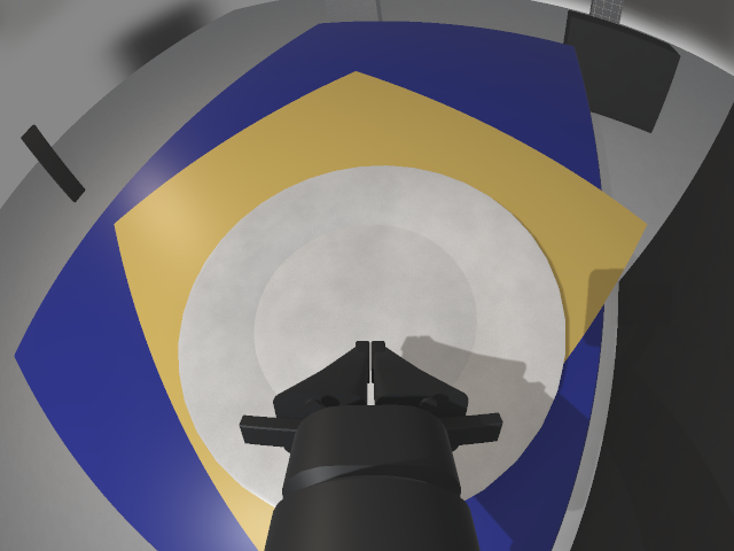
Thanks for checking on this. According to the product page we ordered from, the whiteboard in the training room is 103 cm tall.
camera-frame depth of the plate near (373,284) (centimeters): 22
